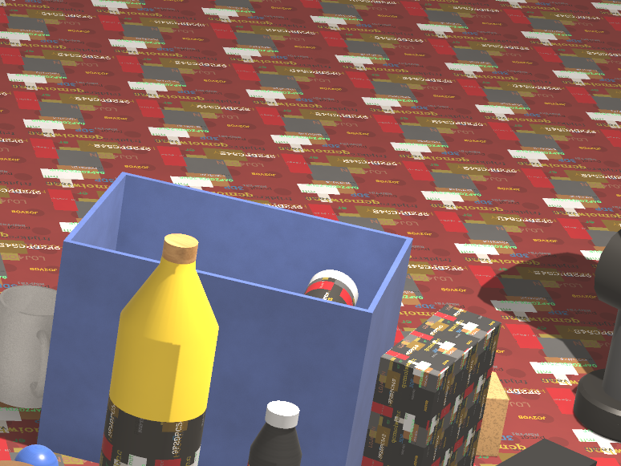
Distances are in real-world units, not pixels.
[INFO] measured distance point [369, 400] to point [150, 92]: 1.05 meters
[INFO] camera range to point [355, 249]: 2.93 meters
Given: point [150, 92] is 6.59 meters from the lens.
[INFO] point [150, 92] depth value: 6.59 meters
